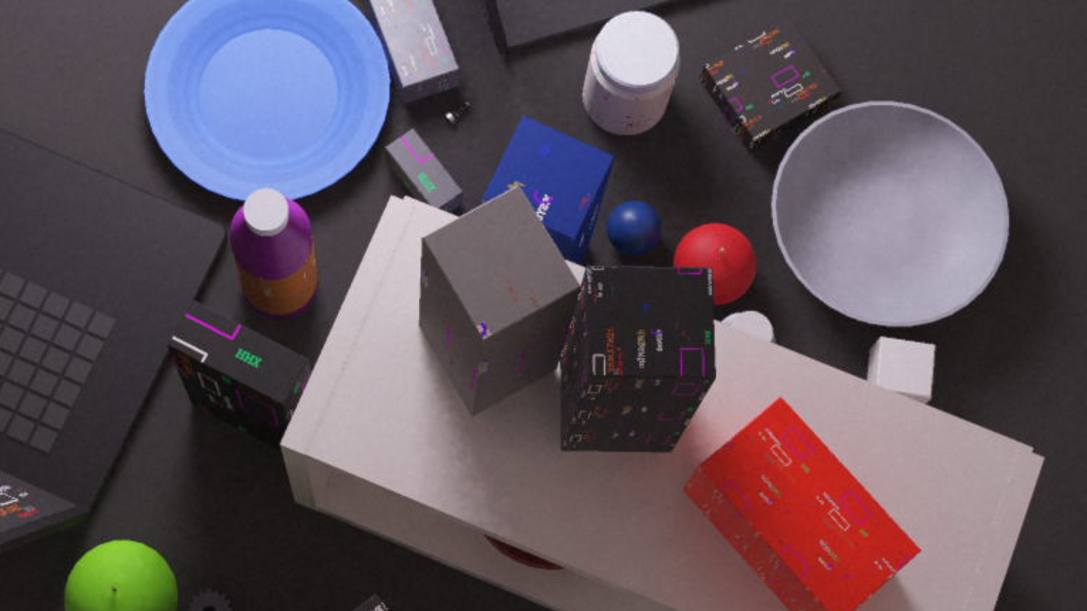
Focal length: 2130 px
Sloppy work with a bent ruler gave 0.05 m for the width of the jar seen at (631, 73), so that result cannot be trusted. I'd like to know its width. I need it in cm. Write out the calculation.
Depth ≈ 157.5 cm
Opposite edges: (590, 59), (672, 87)
Span in pixels = √((672 − 590)² + (87 − 59)²) = 87 px
Real span = depth × span in pixels ÷ focal length = 157.5 × 87 ÷ 2130 = 6.4 cm
